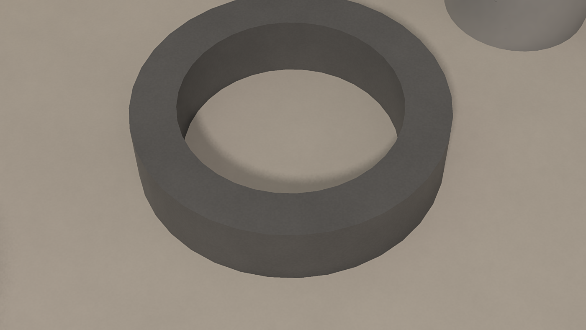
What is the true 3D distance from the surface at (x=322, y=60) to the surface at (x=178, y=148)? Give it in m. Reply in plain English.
roughly 0.075m
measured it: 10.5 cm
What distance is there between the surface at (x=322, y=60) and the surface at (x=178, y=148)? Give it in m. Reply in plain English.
Using the given value, 0.105m.
